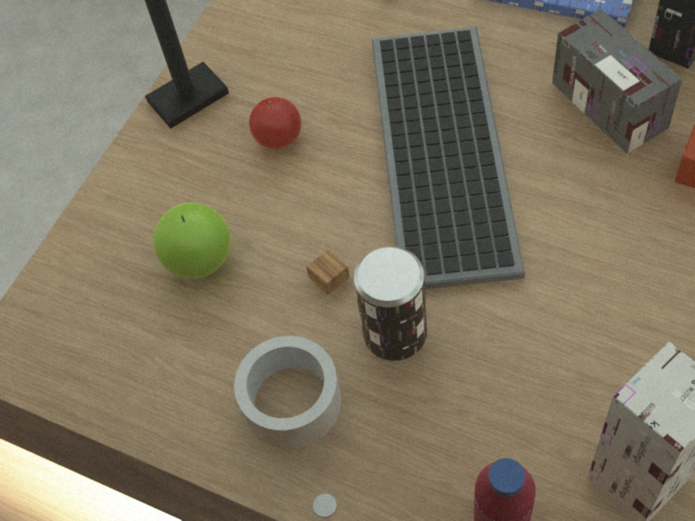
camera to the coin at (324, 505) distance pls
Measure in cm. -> Around 96.5 centimetres.
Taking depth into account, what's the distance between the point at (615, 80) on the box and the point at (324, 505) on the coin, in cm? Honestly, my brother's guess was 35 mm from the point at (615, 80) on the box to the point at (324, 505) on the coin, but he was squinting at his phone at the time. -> Around 54.3 centimetres.
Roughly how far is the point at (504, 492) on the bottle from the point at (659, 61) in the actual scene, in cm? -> Around 52.9 centimetres.
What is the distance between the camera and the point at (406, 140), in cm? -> Around 117 centimetres.
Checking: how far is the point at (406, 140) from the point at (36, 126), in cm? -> Around 138.5 centimetres.
